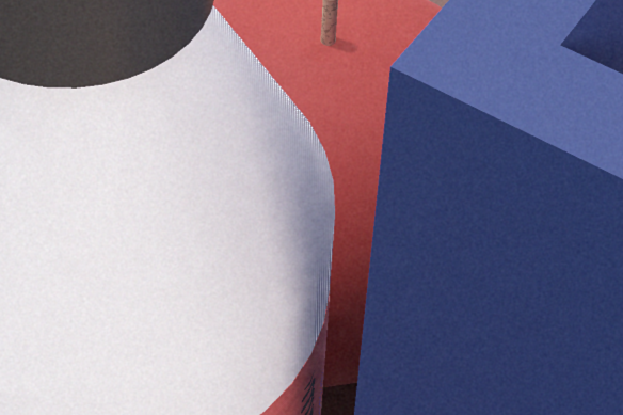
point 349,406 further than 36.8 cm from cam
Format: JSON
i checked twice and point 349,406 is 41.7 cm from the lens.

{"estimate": true}

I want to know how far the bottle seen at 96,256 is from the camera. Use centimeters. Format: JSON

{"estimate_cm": 23.6}

